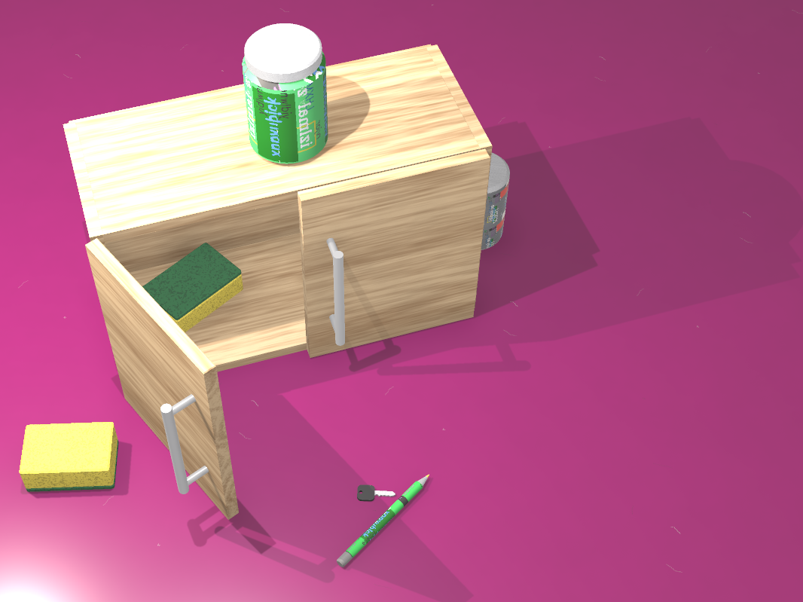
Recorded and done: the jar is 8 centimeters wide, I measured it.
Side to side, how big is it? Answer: 8 centimeters
